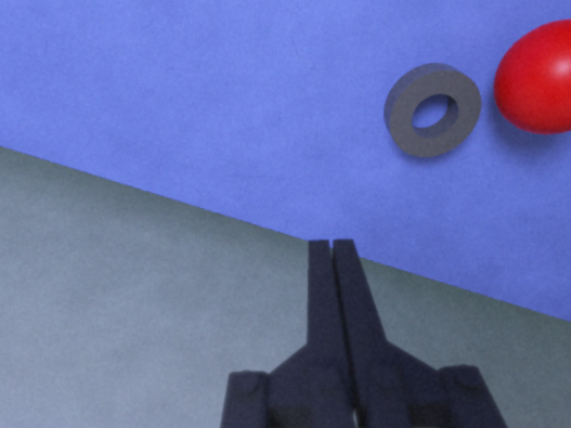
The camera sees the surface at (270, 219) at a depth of 325 mm.
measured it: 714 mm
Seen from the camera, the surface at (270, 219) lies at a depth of 714 mm.
